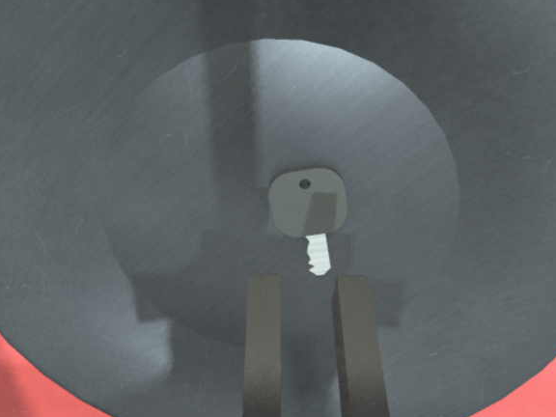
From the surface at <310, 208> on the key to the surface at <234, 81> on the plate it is 52 millimetres.
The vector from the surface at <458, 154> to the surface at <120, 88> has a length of 115 millimetres.
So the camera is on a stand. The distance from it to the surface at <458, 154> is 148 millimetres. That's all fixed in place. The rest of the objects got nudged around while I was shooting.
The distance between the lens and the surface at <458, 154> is 148 millimetres.
